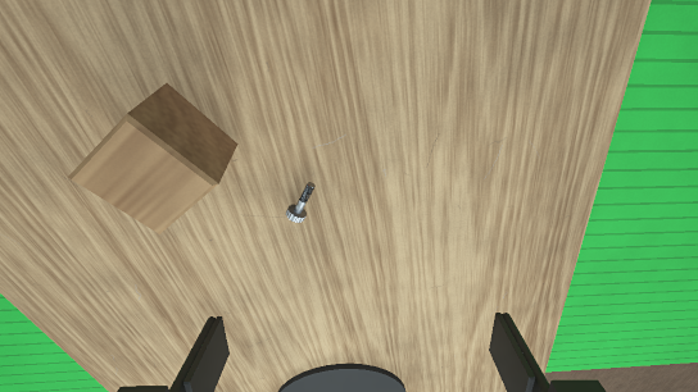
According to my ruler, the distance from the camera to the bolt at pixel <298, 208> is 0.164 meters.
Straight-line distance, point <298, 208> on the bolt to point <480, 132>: 0.09 meters.
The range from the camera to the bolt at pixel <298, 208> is 0.164 meters.
